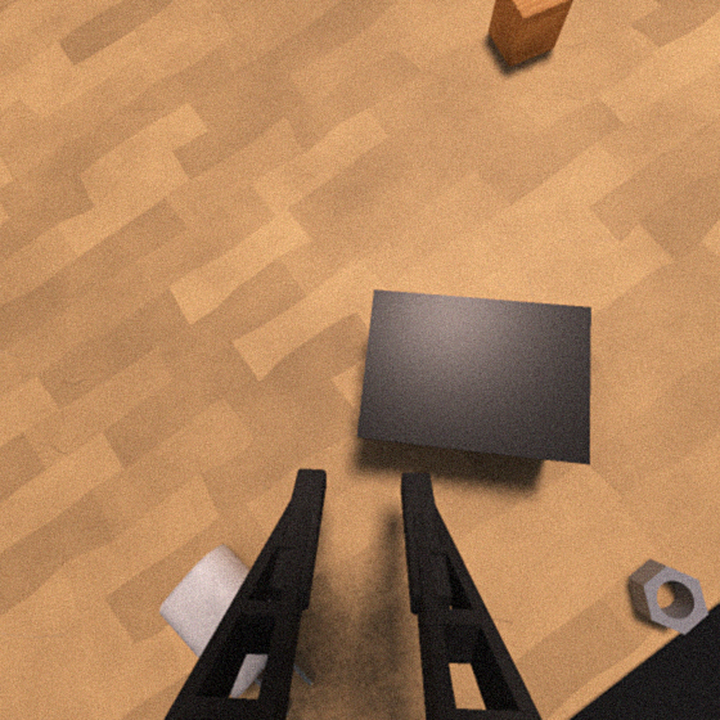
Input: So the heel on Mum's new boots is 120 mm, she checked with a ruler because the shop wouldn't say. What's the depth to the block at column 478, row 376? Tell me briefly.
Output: Roughly 137 mm.
